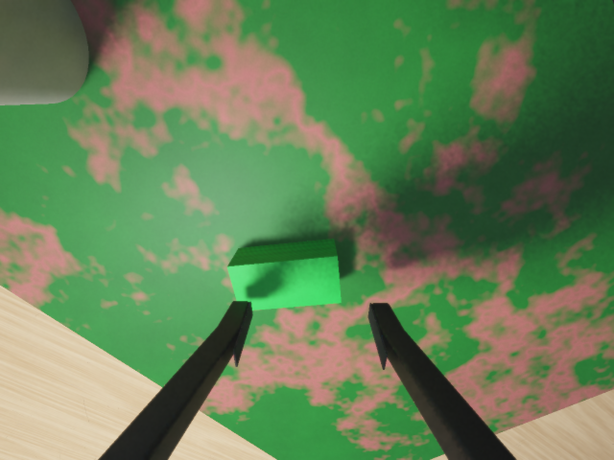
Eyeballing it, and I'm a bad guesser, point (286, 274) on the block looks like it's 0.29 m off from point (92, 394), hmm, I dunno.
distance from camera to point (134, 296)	0.163 m
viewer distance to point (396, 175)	0.129 m
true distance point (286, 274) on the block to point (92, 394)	0.219 m
